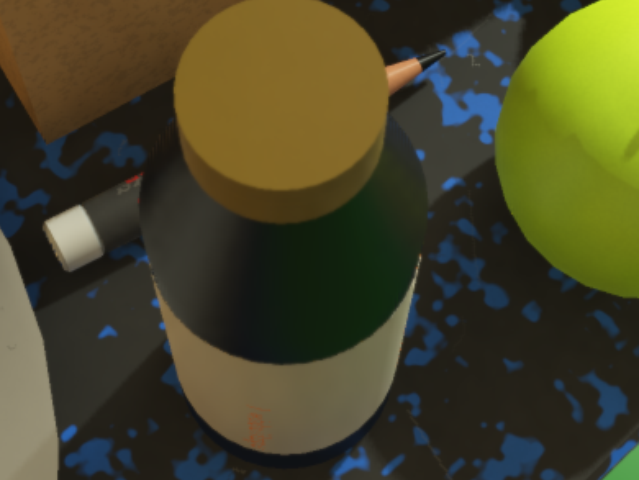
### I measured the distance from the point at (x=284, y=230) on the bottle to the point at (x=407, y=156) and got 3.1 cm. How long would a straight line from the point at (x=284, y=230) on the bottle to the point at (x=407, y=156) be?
3.1 cm

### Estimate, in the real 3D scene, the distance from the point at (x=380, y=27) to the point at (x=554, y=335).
8.4 cm

